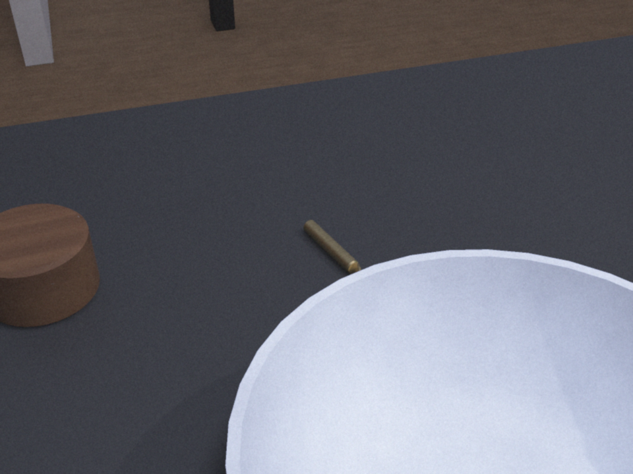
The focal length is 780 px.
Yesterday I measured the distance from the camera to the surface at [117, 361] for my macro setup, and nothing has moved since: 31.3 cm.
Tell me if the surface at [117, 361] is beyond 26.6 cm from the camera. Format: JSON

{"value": true}

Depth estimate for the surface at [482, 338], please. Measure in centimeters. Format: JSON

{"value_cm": 29}

